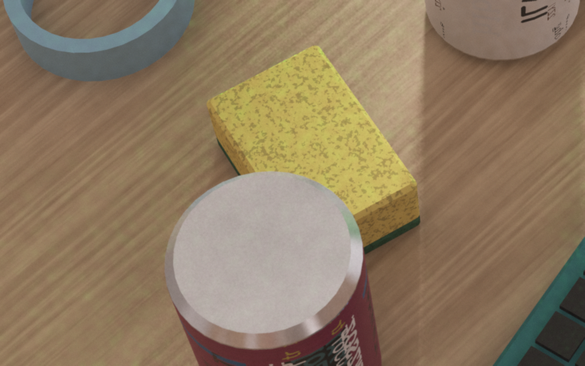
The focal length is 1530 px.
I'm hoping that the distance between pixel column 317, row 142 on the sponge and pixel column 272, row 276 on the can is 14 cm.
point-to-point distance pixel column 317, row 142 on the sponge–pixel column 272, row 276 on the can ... 13 cm
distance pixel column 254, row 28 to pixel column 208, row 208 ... 20 cm
